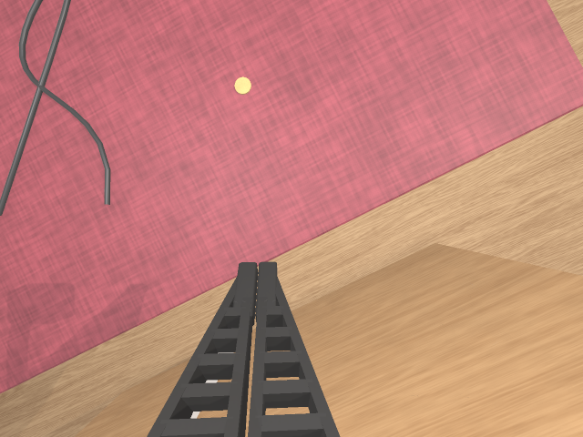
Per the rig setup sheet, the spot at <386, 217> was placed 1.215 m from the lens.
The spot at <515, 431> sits 0.338 m from the camera.
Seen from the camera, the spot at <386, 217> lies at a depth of 1.215 m.
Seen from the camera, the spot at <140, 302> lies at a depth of 0.42 m.
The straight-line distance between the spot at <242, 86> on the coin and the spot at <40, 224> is 0.4 m.
